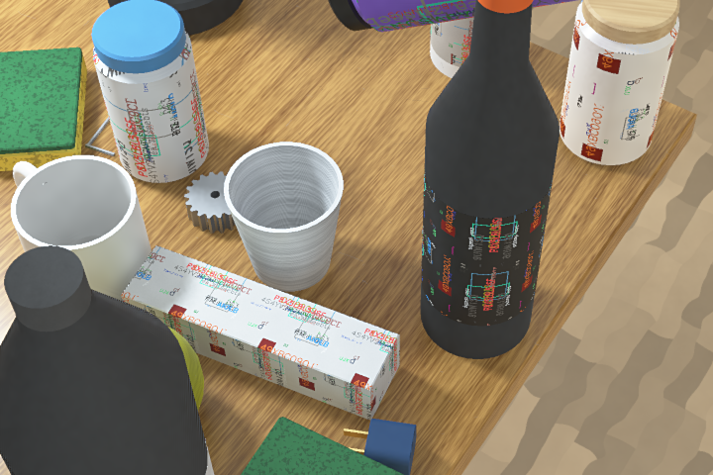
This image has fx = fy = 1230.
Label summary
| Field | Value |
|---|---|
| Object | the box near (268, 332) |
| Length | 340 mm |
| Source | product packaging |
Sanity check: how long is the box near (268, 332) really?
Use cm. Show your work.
Actual size ≈ 34.0 cm (from the question)
There's nothing to calculate: the length is 34.0 cm.
